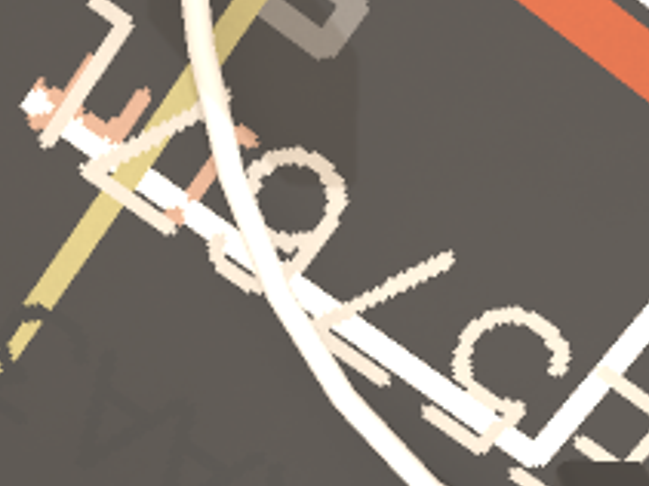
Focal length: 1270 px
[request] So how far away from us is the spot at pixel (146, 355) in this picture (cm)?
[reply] 19.1
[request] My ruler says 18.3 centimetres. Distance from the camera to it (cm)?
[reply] 18.3
